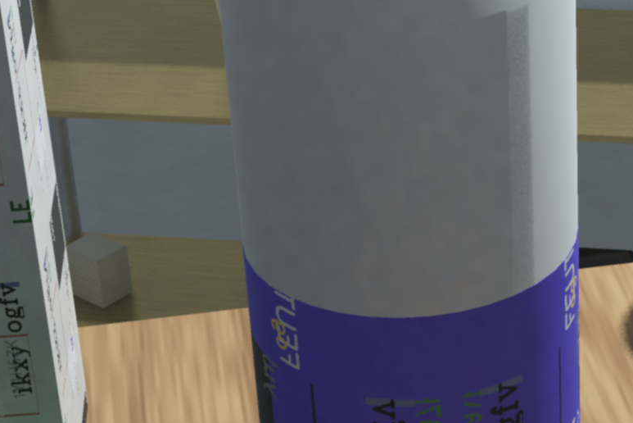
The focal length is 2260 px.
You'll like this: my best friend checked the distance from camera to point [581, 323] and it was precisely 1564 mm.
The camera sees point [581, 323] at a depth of 1564 mm.
